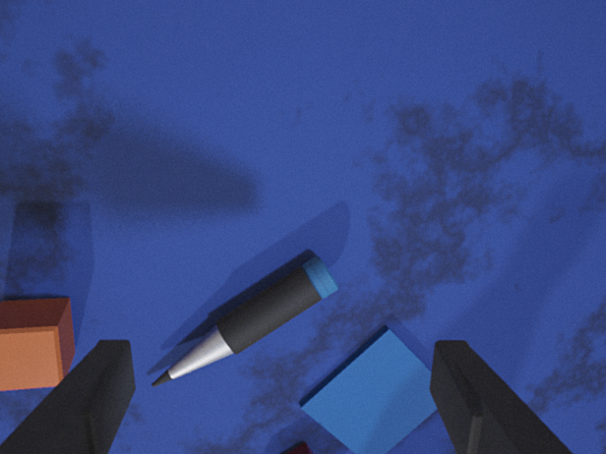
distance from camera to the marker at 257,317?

About 8.5 inches.

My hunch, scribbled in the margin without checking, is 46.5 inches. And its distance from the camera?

About 8.5 inches.

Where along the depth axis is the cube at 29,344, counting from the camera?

About 7.3 inches.

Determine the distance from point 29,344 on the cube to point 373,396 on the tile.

About 6.6 inches.

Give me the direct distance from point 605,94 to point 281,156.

About 6.3 inches.

